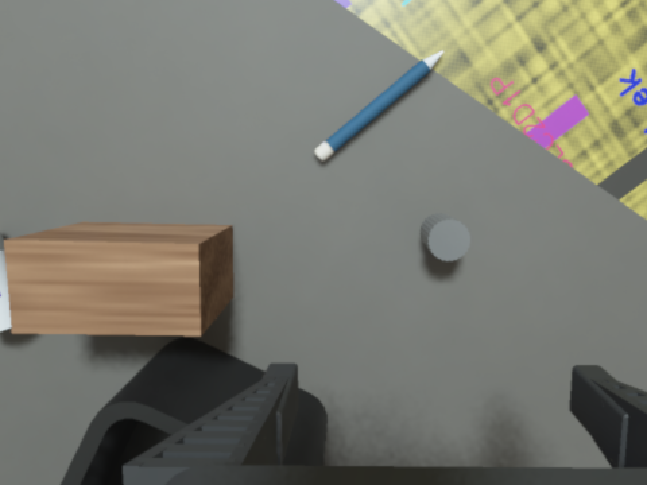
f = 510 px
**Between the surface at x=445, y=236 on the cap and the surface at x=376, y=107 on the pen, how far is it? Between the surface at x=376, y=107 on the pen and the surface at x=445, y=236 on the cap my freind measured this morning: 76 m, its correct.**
Roughly 76 mm. The 76 m figure must have the wrong number or unit.

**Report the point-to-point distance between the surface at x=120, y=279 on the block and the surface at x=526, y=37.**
234 mm

